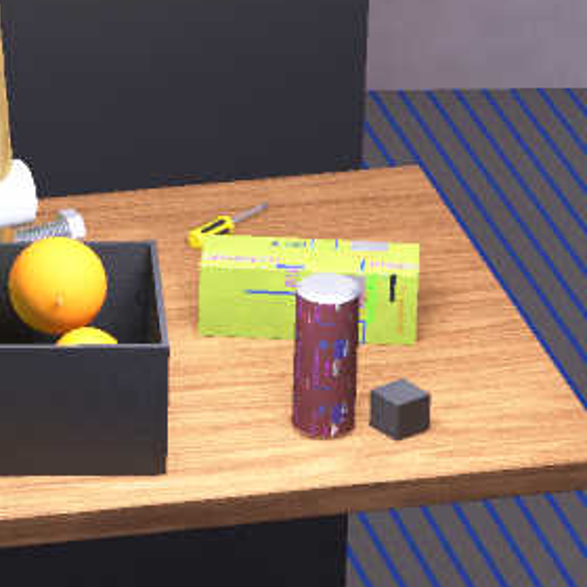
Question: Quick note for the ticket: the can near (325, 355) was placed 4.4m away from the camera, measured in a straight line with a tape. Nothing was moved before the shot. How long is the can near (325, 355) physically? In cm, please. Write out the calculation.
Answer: Depth = 440.0 cm (your figure)
Edges: (322, 439), (329, 273)
Size in pixels = sqrt((329 - 322)^2 + (439 - 273)^2) = 166 px
Focal length: about 5140 px
True size = depth * size in pixels / focal length = 440.0 * 166 / 5140 = 14.2 cm
